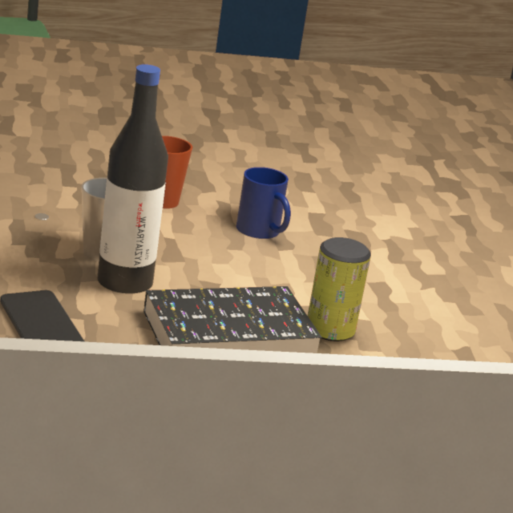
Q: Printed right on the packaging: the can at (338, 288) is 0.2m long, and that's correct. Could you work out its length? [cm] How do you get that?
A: True span = 20.0 cm (given)
No estimate is needed, so the answer is 20.0 cm.
